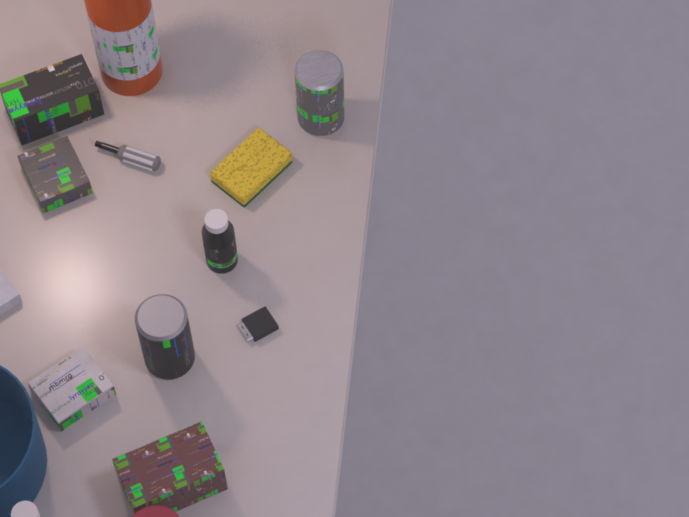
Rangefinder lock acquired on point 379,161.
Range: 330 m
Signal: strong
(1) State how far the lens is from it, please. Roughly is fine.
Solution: Roughly 3.6 m. The 330 m figure must have the wrong number or unit.
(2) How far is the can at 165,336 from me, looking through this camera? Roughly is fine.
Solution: 2.3 m
